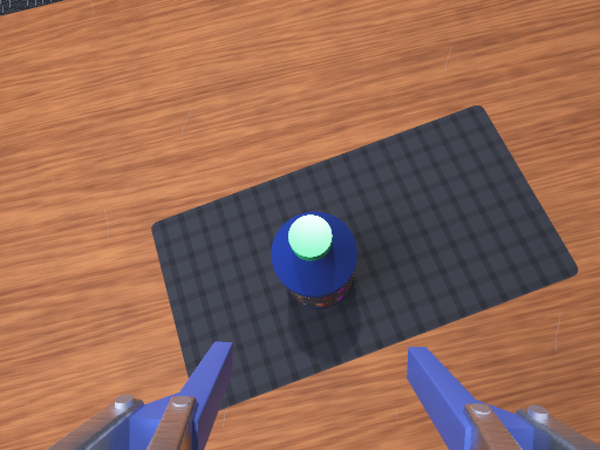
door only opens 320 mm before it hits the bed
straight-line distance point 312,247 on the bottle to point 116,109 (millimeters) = 387
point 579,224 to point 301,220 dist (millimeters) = 333
